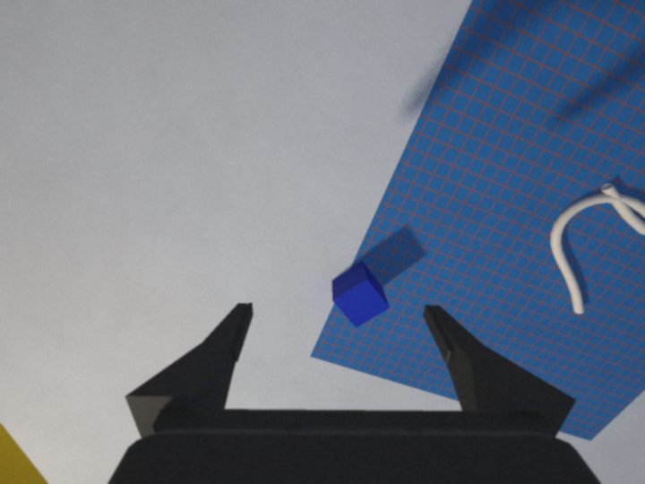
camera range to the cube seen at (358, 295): 208 mm
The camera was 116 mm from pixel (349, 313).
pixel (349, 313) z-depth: 116 mm
